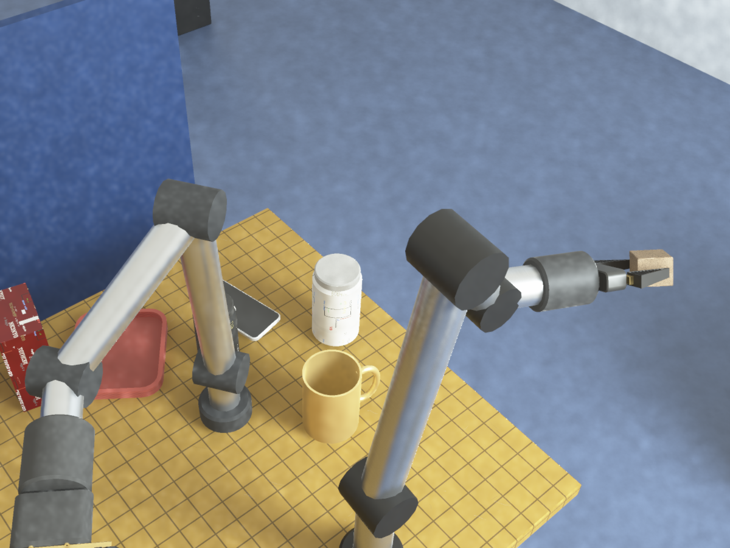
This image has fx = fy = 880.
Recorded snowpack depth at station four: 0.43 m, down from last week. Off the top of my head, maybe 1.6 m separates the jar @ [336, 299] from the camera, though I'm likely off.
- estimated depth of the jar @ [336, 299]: 1.34 m.
